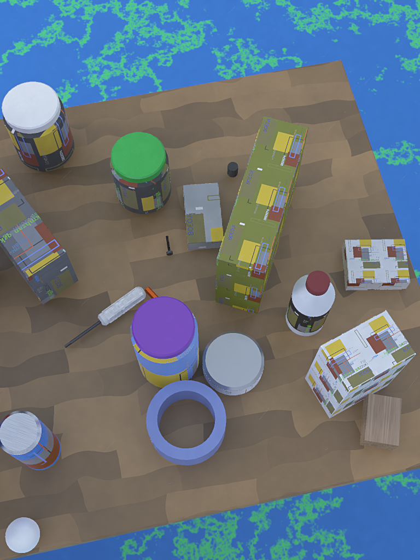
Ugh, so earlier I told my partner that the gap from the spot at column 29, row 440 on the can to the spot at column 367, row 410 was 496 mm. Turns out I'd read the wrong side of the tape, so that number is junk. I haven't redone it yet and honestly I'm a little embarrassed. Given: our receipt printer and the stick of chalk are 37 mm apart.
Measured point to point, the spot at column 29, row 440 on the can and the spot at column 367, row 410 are 438 mm apart.
